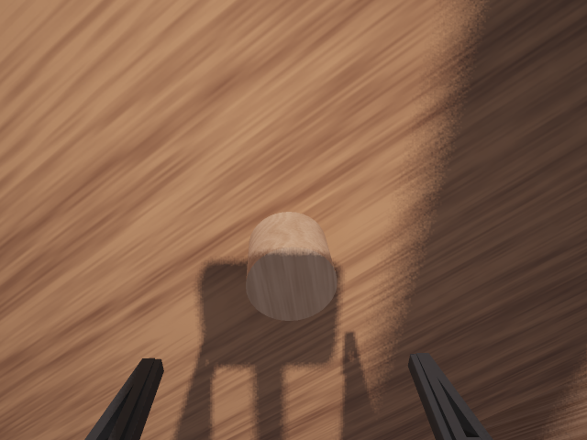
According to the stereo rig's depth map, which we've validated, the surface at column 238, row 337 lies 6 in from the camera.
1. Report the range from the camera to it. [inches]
That's 6 in.
